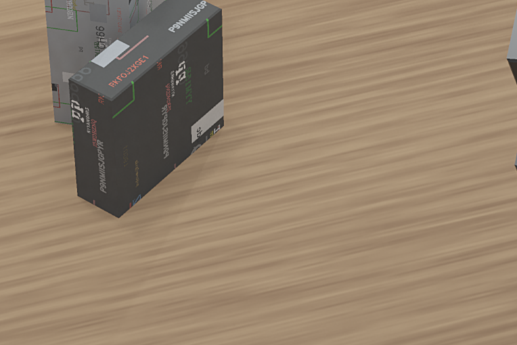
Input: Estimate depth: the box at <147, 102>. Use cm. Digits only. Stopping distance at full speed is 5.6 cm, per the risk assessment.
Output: 108.9
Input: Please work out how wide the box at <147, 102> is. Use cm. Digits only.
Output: 9.6
